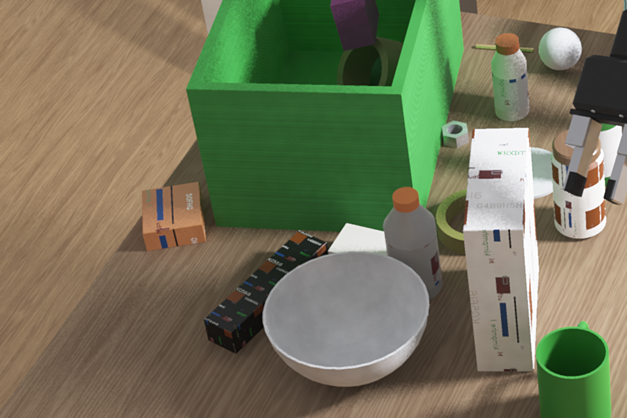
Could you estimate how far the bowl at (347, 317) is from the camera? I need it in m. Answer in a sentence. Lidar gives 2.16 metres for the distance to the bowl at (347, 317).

The distance between the lens and the bowl at (347, 317) is 2.16 metres.

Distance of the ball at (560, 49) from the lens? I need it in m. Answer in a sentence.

The ball at (560, 49) has a depth from the camera of 2.44 metres.

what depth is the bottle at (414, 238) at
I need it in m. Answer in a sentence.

In camera coordinates, the bottle at (414, 238) has a depth of 2.11 metres.

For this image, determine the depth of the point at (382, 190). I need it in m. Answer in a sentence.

In camera coordinates, the point at (382, 190) has a depth of 2.23 metres.

